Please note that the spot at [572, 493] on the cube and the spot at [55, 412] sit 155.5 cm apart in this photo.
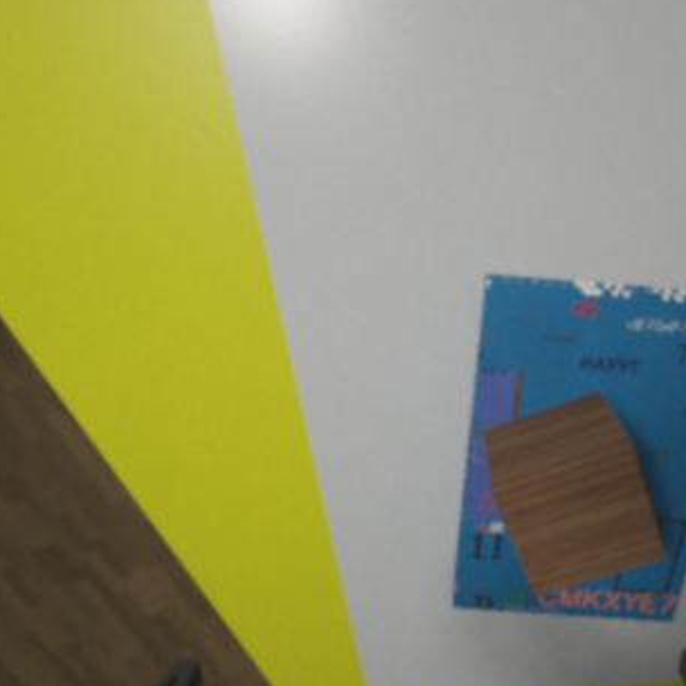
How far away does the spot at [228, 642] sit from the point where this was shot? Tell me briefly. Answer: 177.1 cm.
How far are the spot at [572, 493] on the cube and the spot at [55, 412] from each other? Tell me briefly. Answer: Straight line: 155.5 cm.
